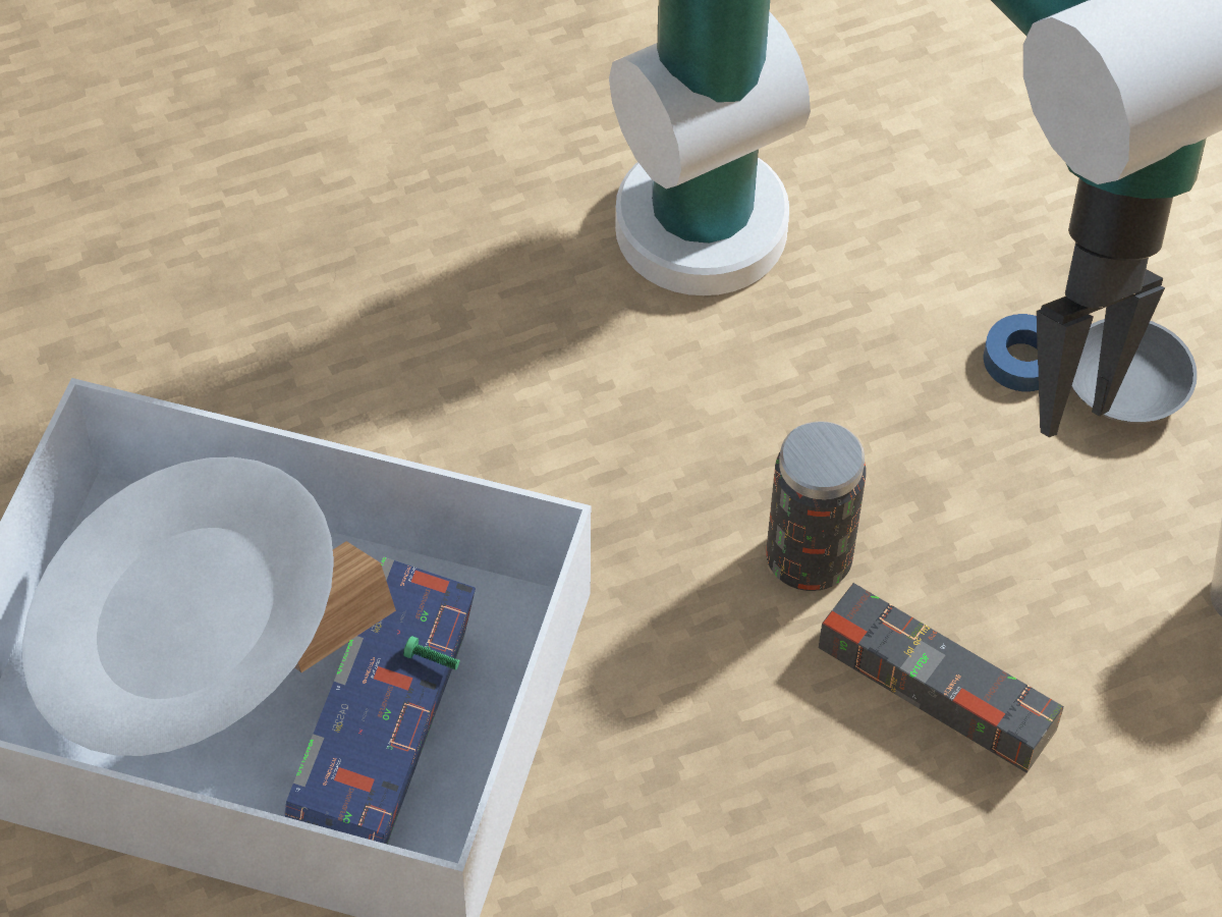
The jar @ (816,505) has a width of 0.2 feet.
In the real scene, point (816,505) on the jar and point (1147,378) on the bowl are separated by 1.2 feet, point to point.
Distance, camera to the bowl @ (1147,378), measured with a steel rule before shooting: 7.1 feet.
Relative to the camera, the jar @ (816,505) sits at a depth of 6.4 feet.
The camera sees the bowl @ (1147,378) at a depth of 7.1 feet.
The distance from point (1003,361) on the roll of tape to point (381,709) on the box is 1.9 feet.
